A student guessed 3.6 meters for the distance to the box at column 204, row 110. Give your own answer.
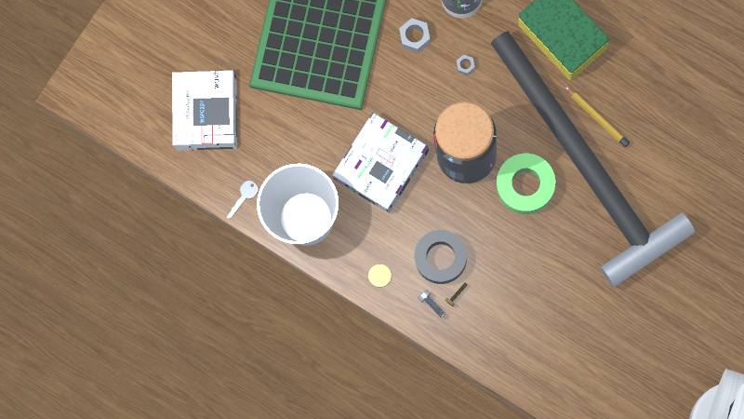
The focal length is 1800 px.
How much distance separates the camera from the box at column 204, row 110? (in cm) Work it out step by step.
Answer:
Real span ≈ 7.2 cm
Edges: (172, 110), (236, 110)
Span in the image = 236 − 172 = 64 px
Depth = focal length × real span ÷ span in the image = 1800 × 7.2 ÷ 64 = 202.5 cm
